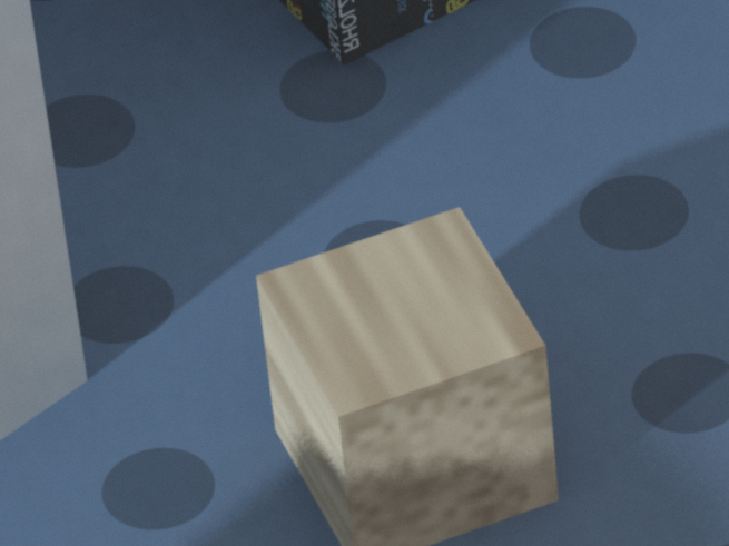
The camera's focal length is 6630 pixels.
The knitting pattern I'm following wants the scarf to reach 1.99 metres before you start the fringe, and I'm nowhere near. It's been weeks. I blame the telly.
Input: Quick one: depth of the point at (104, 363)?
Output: 1.009 metres
